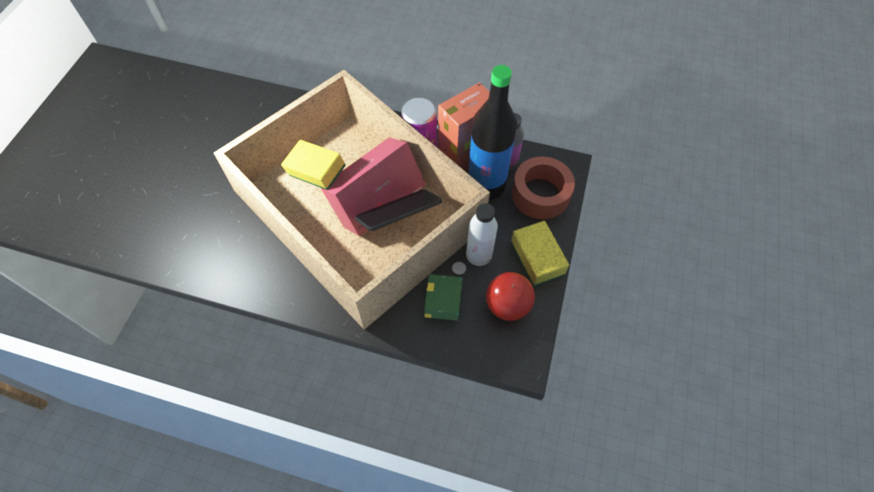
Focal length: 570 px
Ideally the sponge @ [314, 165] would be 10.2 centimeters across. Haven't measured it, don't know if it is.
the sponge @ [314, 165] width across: 6.8 centimeters
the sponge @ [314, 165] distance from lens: 100.4 centimeters
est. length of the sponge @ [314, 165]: 10.1 centimeters
